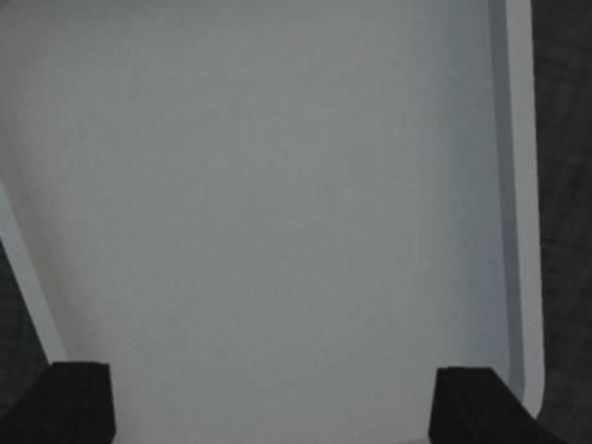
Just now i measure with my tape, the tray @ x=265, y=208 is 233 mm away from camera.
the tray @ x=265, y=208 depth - 233 mm
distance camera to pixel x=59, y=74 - 213 mm
